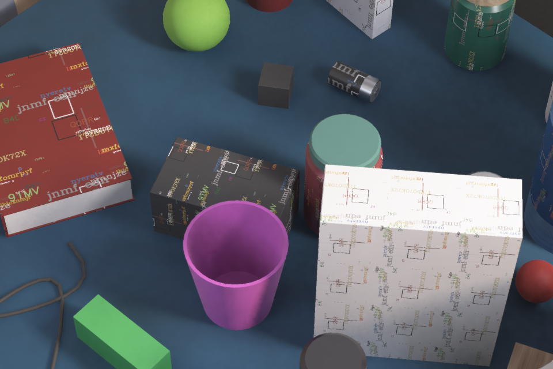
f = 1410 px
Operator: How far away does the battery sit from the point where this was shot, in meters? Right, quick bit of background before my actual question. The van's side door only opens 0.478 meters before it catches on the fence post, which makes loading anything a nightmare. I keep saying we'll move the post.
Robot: 1.431 meters
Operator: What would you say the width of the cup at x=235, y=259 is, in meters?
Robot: 0.088 meters
